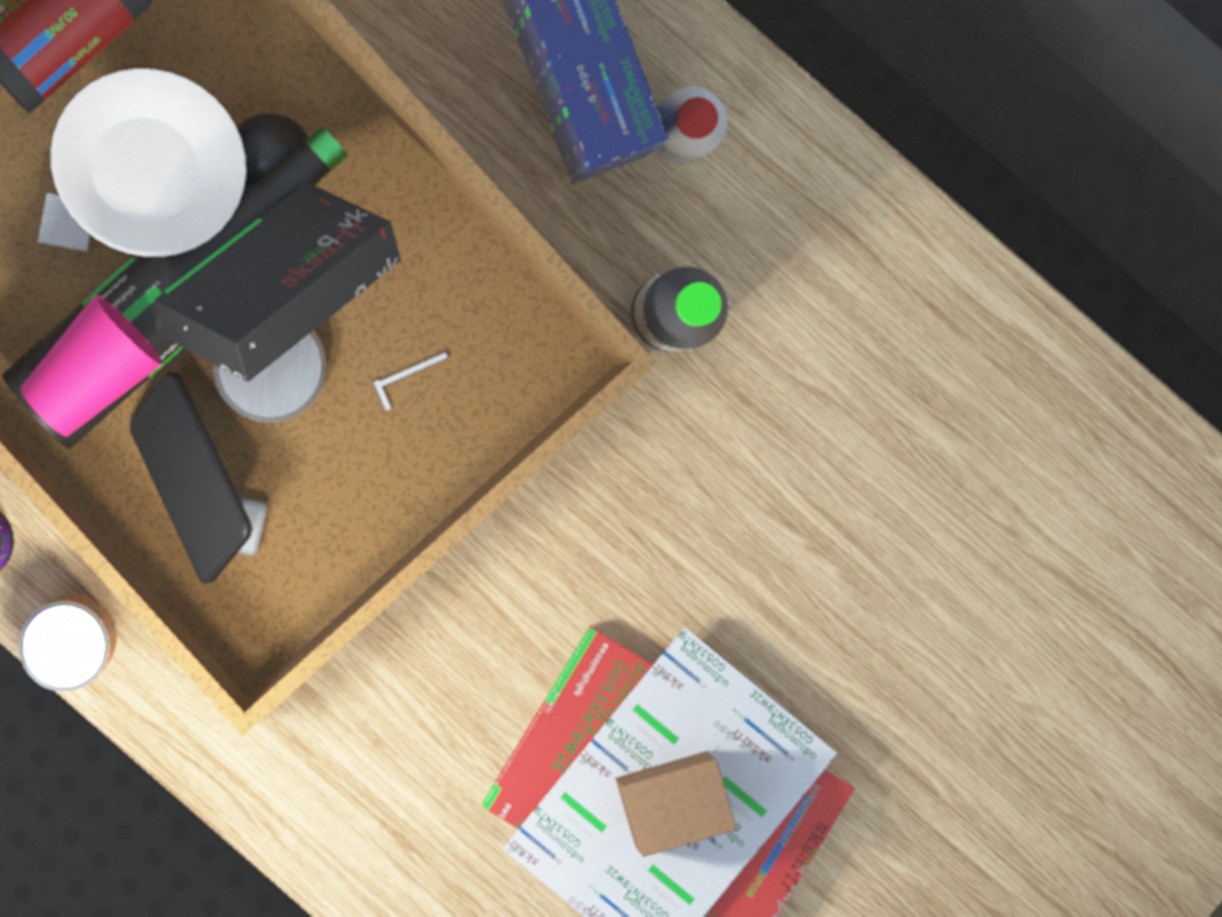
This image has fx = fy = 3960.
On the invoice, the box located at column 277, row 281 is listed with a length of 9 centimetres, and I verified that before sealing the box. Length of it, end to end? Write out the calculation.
Real span ≈ 9.0 cm (your figure)
So the length is 9.0 cm.
